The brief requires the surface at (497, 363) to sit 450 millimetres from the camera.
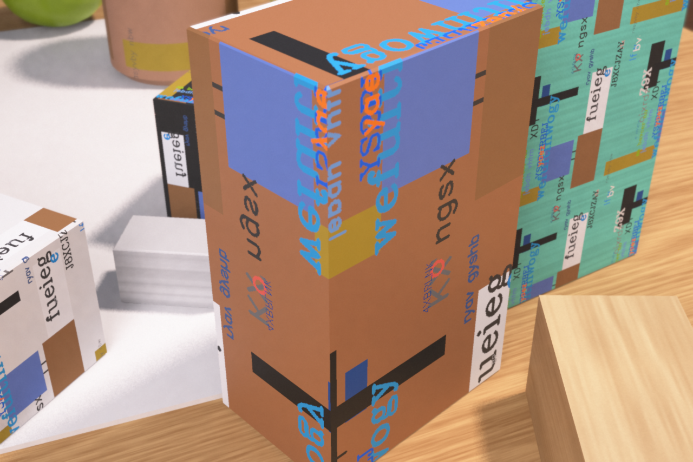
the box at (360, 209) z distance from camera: 264 millimetres
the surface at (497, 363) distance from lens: 365 millimetres
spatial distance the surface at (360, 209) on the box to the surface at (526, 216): 135 millimetres
